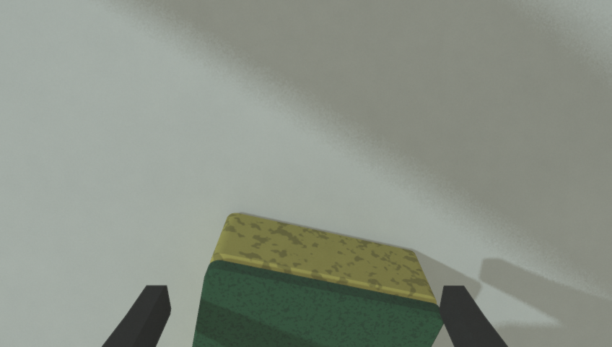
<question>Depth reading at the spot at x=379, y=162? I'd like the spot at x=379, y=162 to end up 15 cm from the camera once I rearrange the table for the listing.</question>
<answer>The camera is 12 cm from the spot at x=379, y=162.</answer>
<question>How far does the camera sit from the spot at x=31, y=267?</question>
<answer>14 cm.</answer>
